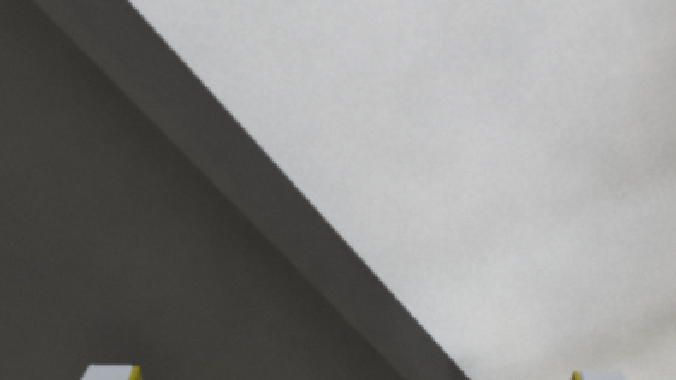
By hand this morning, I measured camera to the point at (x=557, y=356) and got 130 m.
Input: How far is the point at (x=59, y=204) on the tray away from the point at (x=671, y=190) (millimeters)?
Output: 93 millimetres.
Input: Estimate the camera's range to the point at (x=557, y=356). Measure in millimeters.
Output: That 130 m doesn't fit this picture. I'd estimate 131 millimetres.
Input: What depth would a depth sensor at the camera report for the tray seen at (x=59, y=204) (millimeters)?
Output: 105 millimetres.
